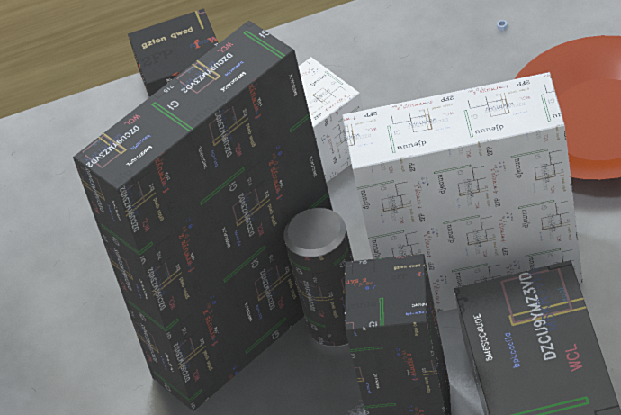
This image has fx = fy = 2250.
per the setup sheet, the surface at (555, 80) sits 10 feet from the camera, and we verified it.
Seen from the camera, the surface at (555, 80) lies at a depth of 10 feet.
